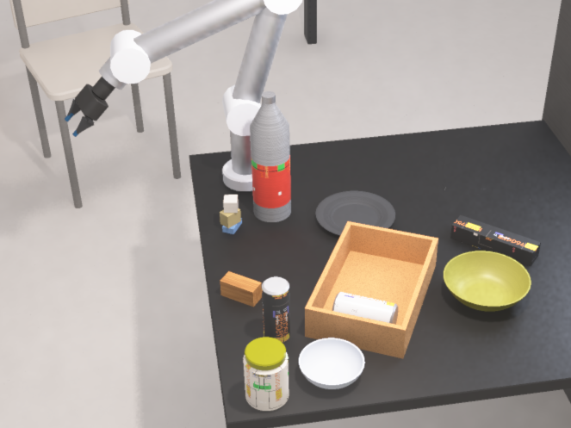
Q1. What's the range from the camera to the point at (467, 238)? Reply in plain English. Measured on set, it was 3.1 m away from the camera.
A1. The camera is 3.1 m from the point at (467, 238).

